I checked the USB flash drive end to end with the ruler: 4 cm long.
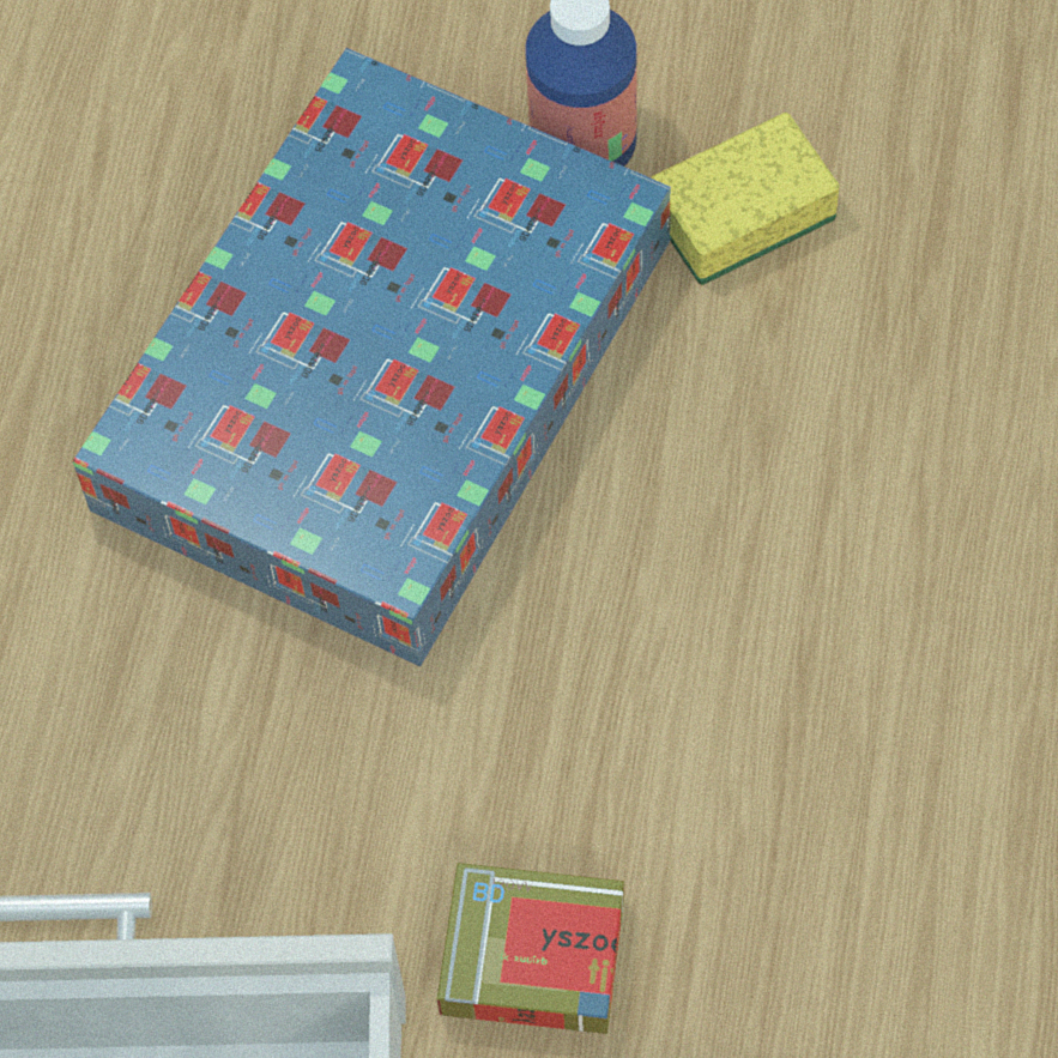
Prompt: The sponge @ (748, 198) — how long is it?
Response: about 9 cm

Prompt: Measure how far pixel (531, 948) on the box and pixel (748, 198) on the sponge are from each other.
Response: about 43 cm

